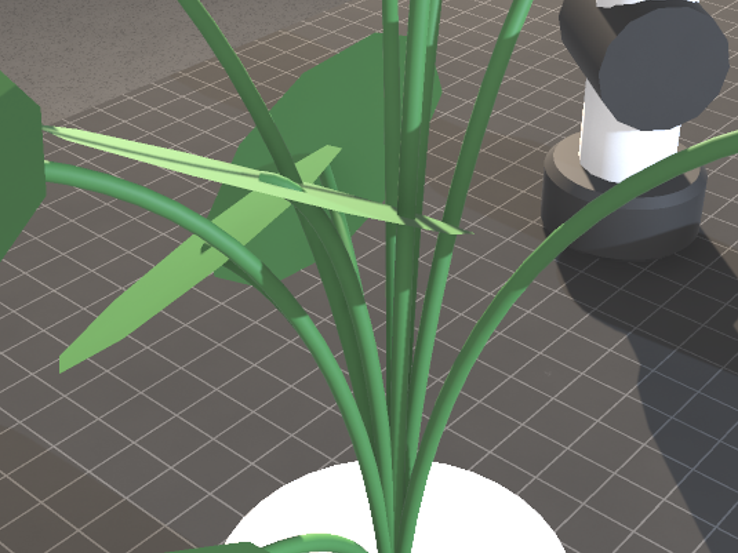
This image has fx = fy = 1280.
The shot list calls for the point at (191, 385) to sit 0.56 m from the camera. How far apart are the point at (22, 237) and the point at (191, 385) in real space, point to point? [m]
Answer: 0.144
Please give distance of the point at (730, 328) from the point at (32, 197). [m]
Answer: 0.4
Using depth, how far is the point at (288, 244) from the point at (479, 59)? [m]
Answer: 0.435
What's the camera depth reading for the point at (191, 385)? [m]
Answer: 0.518
